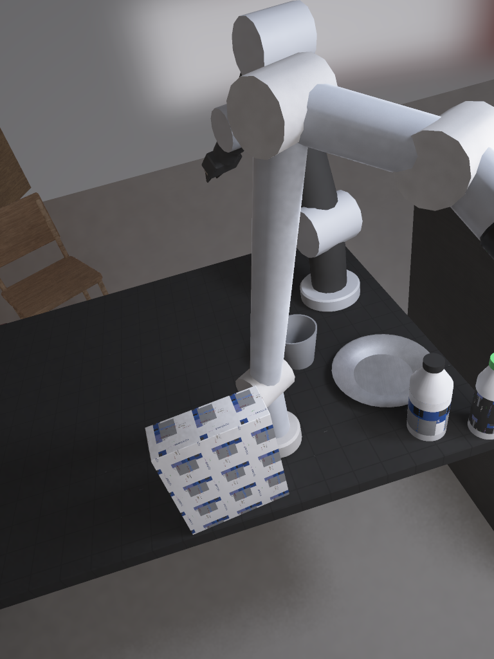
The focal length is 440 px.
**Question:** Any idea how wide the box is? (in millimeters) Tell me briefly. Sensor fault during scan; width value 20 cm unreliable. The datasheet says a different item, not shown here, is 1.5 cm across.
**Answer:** Something like 161 mm.

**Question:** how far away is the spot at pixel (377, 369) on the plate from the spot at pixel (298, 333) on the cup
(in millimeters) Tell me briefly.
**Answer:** Around 177 mm.

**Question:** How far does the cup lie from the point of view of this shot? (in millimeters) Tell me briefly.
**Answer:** The cup sits about 923 mm away.

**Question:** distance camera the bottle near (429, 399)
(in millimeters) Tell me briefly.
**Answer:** Roughly 656 mm from the viewpoint.

